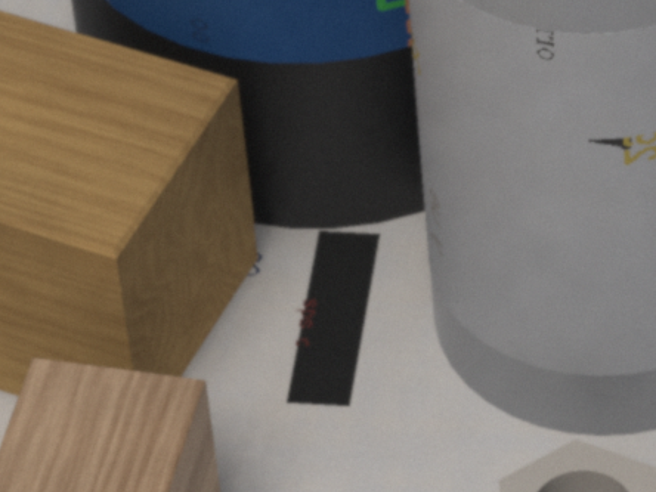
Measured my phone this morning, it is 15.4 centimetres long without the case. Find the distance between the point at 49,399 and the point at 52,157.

The Euclidean distance from the point at 49,399 to the point at 52,157 measures 4.4 centimetres.

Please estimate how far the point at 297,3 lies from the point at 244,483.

Measured point to point, the point at 297,3 and the point at 244,483 are 7.9 centimetres apart.

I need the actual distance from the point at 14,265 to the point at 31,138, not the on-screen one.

Taking depth into account, the point at 14,265 and the point at 31,138 are 2.1 centimetres apart.

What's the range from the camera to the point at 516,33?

The depth of the point at 516,33 is 71.1 centimetres.

